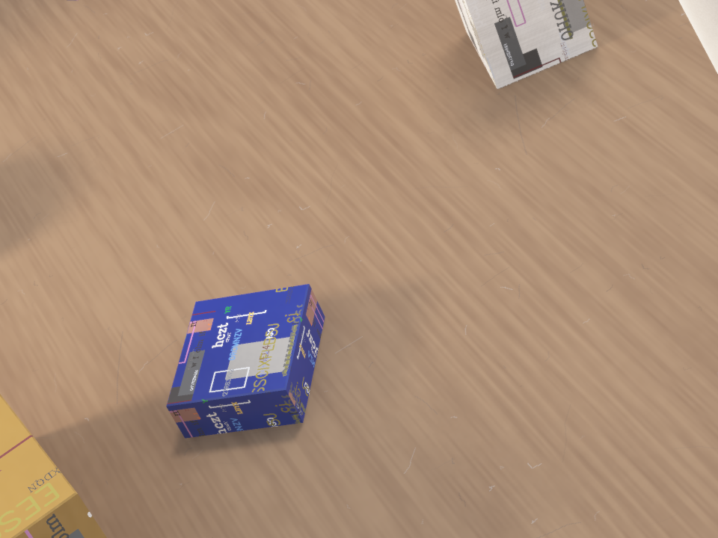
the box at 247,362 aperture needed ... 7.7 cm.
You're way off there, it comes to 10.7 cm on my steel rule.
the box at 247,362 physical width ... 10.7 cm.
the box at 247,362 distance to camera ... 135.5 cm.
